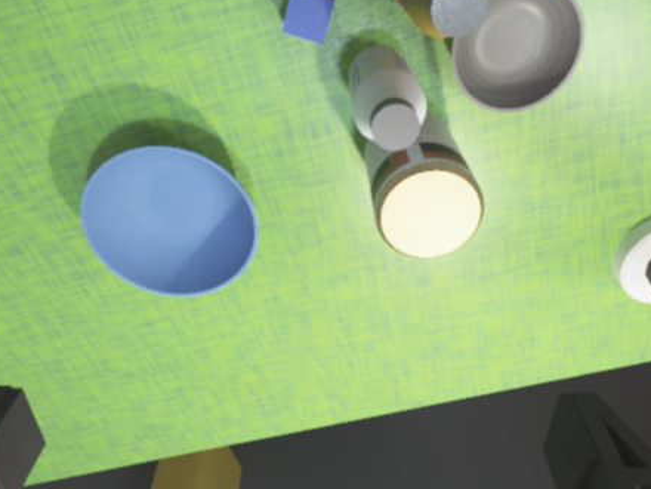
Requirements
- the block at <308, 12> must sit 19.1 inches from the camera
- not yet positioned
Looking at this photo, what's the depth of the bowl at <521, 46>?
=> 16.3 inches
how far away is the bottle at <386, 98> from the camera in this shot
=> 13.6 inches
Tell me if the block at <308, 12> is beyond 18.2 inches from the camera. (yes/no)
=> no
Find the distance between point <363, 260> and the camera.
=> 20.6 inches
